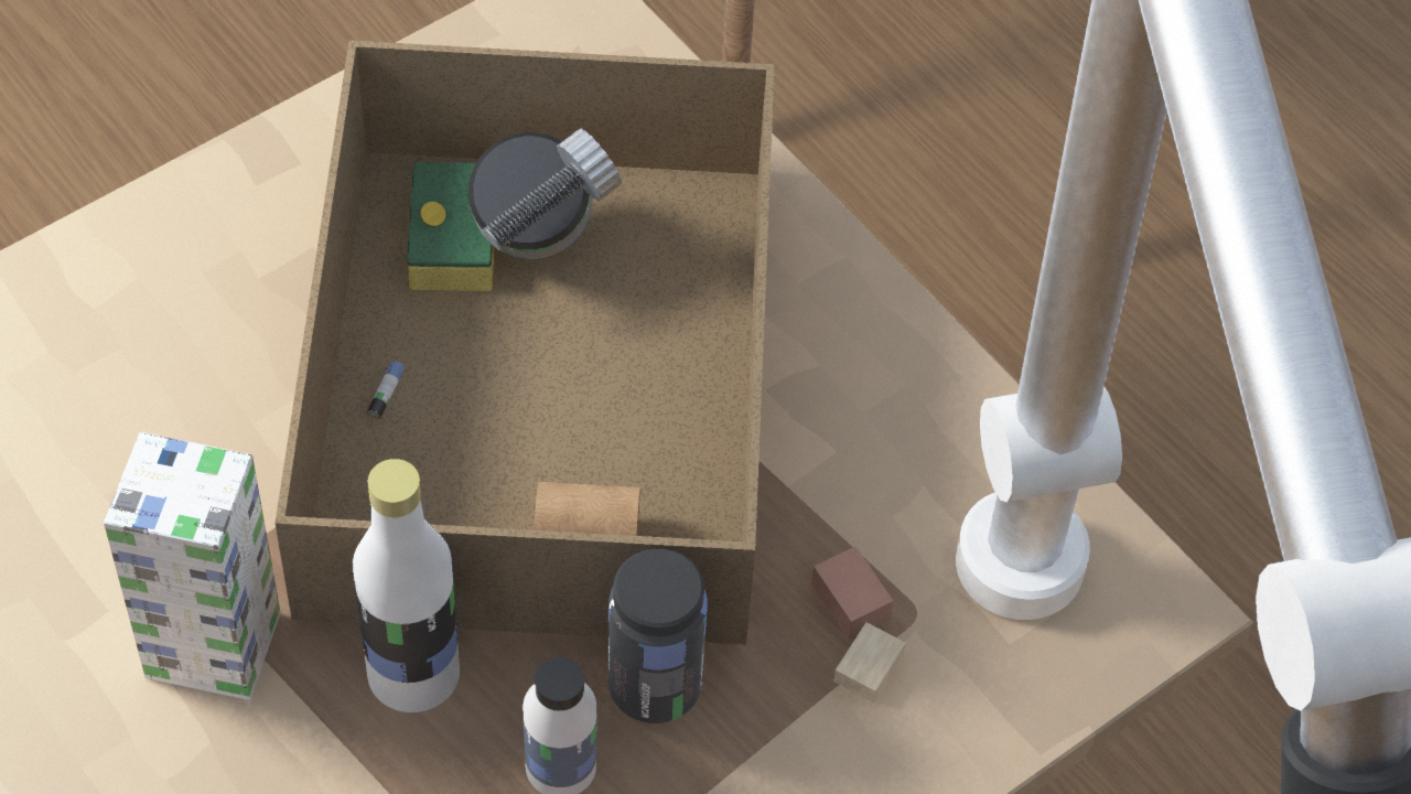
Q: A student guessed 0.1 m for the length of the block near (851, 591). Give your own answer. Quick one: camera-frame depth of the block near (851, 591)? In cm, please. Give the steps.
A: Real size ≈ 5.3 cm
Edges: (829, 559), (875, 626)
Apparent size = sqrt((875 - 829)^2 + (626 - 559)^2) = 81 px
Focal length ≈ 2820 px
Distance = focal length * real size / apparent size = 2820 * 5.3 / 81 = 184.5 cm
